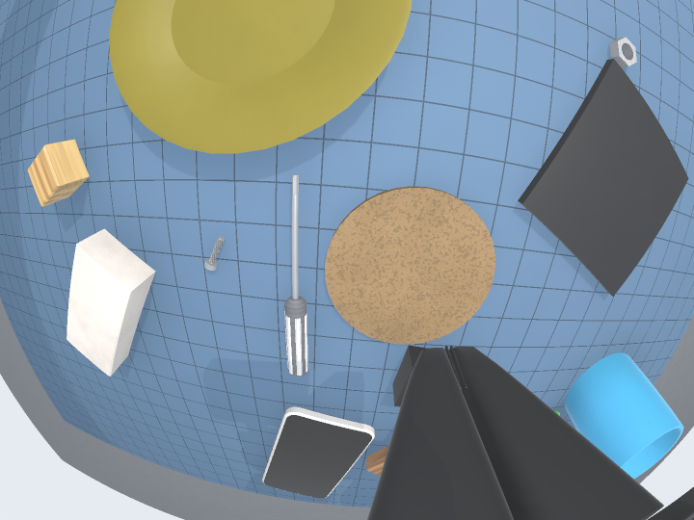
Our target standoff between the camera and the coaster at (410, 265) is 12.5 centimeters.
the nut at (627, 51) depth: 10.4 centimeters.
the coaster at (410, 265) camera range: 16.7 centimeters.
